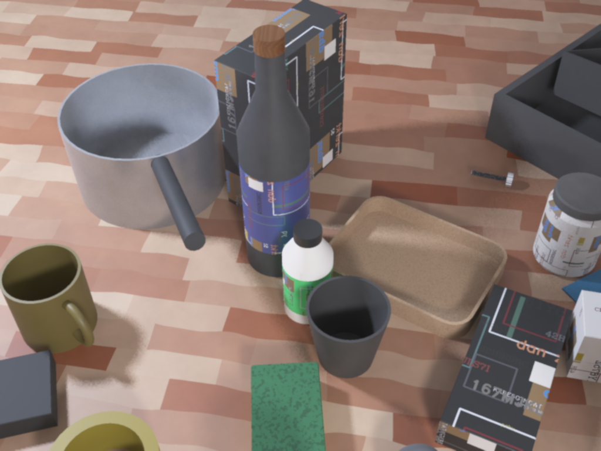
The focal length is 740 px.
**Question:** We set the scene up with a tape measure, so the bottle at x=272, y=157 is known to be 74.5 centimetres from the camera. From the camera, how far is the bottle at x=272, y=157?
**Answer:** That's 74.5 centimetres.

